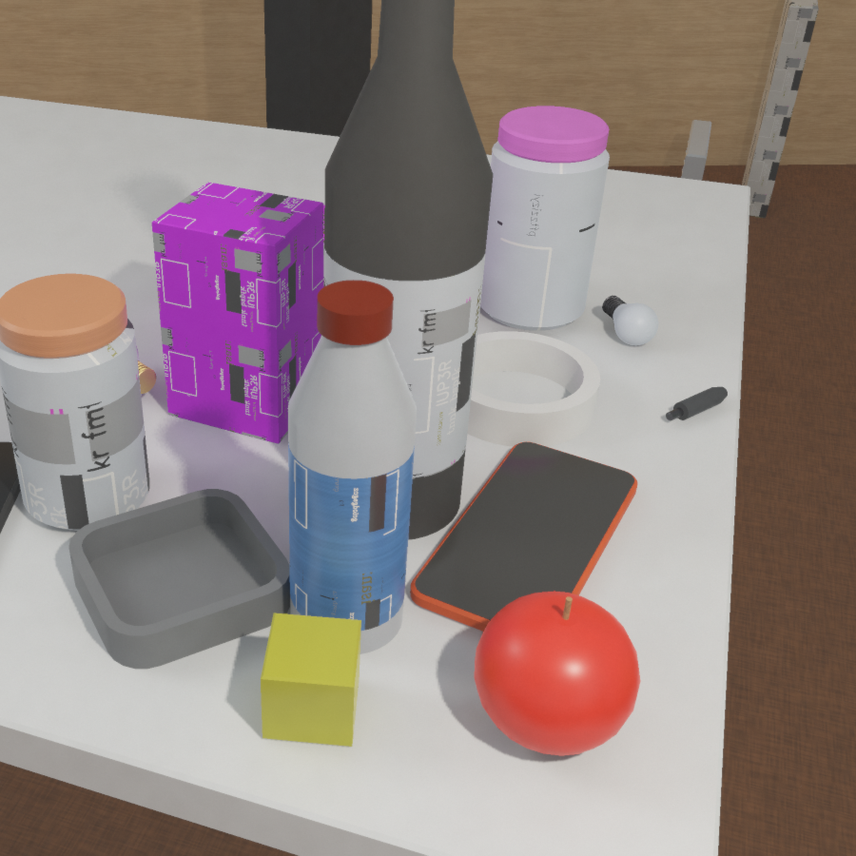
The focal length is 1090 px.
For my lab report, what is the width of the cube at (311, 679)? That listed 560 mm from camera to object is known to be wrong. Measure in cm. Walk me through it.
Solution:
Distance ≈ 43.9 cm
Endpoints: (262, 674), (357, 683)
Apparent size = √((357 - 262)² + (683 - 674)²) = 95 px
Real size = distance × apparent size / focal length = 43.9 × 95 / 1090 = 3.8 cm
